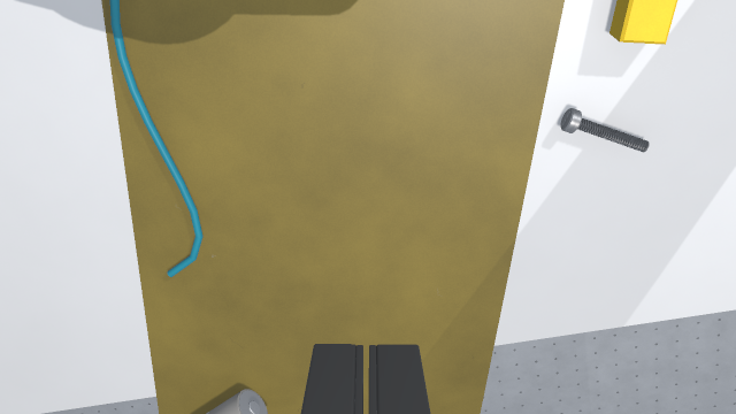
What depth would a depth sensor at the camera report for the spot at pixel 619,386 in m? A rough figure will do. approx. 1.5 metres
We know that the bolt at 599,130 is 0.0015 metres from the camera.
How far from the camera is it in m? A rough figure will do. 0.0015 metres can't be right. It looks like about 0.31 metres.
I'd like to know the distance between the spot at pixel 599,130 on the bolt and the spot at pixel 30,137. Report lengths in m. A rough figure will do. approx. 0.28 metres
